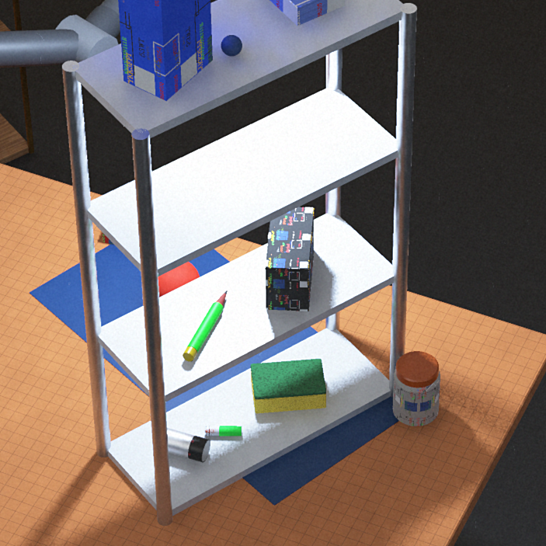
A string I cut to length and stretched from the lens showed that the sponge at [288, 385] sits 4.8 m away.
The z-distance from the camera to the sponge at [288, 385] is 4.8 m.
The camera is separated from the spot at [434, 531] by 4.6 m.
